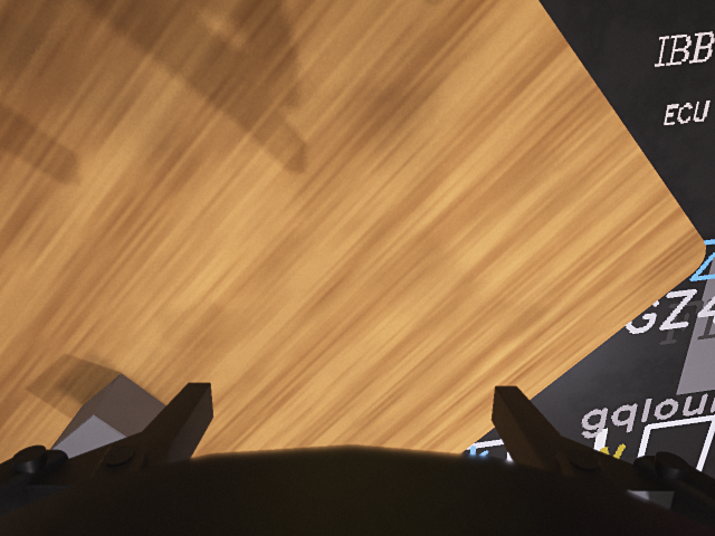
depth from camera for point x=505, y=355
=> 19.5 cm
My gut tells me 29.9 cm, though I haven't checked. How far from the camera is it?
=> 19.5 cm
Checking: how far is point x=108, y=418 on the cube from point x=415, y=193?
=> 14.7 cm
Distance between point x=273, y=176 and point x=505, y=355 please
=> 13.2 cm
